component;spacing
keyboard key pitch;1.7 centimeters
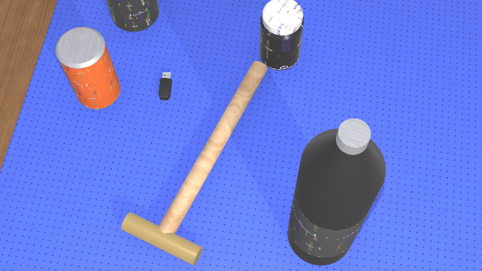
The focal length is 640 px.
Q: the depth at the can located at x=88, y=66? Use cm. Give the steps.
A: True size ≈ 6.3 cm
Opposite edges: (68, 77), (110, 57)
Size in pixels = √((110 - 68)² + (77 - 57)²) = 47 px
Depth = focal length × true size / size in pixels = 640 × 6.3 / 47 = 85.8 cm
